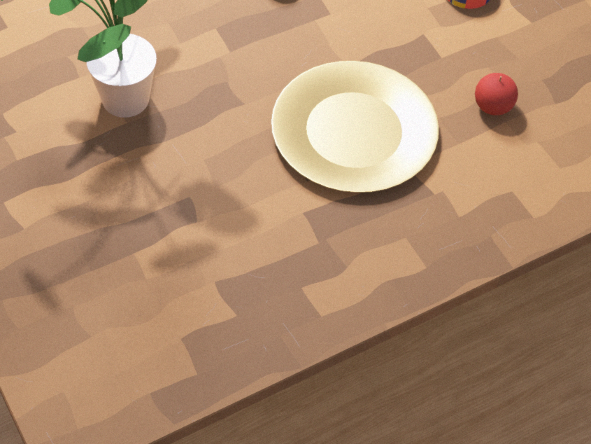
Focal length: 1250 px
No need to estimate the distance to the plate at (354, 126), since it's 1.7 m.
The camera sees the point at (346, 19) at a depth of 1.82 m.
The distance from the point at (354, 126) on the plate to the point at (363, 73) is 0.09 m.
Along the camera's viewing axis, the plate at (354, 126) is 1.7 m out.
